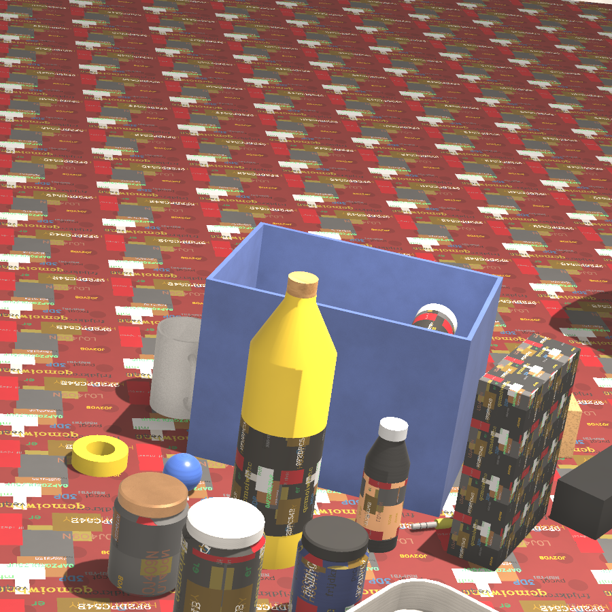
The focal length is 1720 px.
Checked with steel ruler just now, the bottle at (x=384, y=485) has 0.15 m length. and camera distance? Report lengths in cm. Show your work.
Physical size: about 15.0 cm (as stated)
Opposite edges: (372, 551), (395, 417)
Size in the image = sqrt((395 - 372)^2 + (551 - 417)^2) = 136 px
Depth = focal length * physical size / size in the image = 1720 * 15.0 / 136 = 189.7 cm
